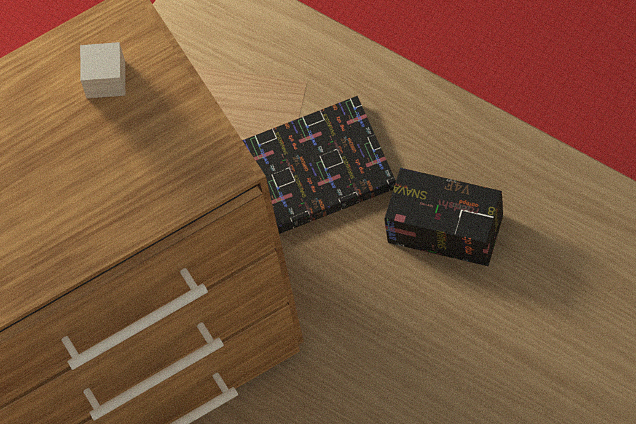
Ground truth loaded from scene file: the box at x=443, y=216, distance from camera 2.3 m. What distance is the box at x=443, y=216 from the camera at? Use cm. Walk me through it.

Distance = 230.0 cm (as stated)
No estimate is needed, so the answer is 230.0 cm.
